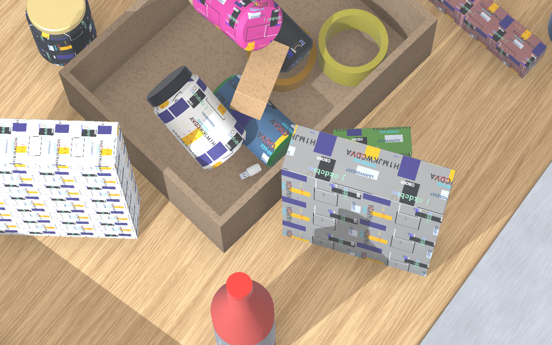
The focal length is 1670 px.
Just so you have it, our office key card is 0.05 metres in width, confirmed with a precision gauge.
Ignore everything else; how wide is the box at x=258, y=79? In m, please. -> 0.04 metres
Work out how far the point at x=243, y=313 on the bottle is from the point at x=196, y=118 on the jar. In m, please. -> 0.31 metres
